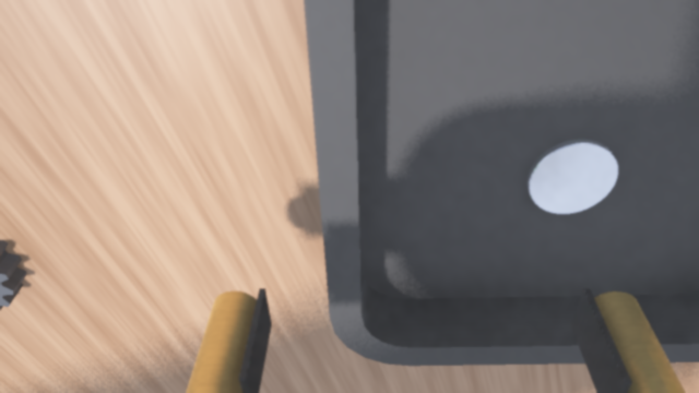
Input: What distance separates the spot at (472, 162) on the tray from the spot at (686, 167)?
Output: The distance is about 1.9 inches.
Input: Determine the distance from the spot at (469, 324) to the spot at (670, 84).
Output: Approximately 2.9 inches.
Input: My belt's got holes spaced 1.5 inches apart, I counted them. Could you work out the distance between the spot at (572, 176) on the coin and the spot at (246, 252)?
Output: It comes to 3.3 inches.
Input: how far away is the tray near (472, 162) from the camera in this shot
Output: Depth: 4.7 inches.
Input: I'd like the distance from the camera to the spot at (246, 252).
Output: 5.5 inches.
